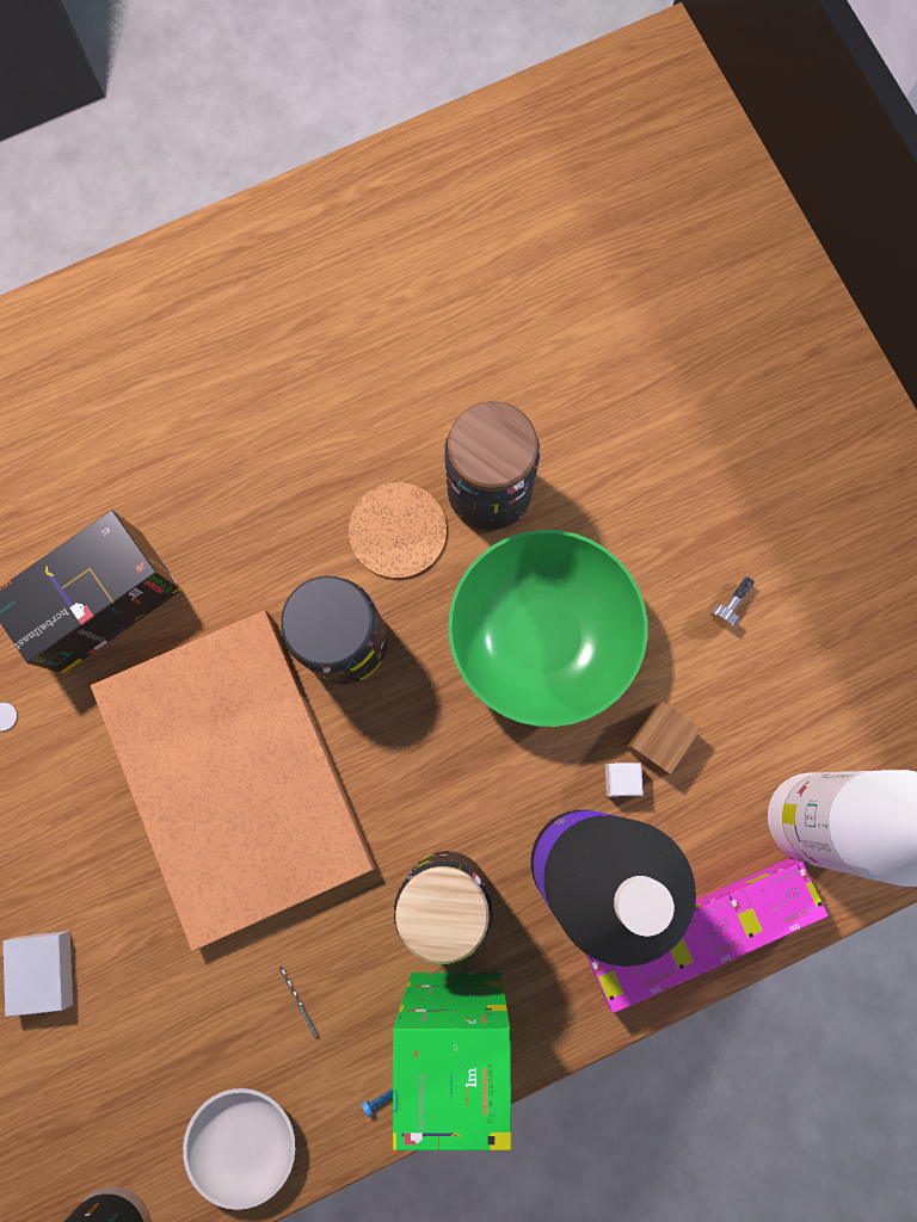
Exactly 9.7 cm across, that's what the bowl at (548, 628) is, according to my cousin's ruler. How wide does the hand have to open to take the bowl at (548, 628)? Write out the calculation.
Actual size ≈ 9.7 cm (from the question)
There's nothing to calculate: the width is 9.7 cm.
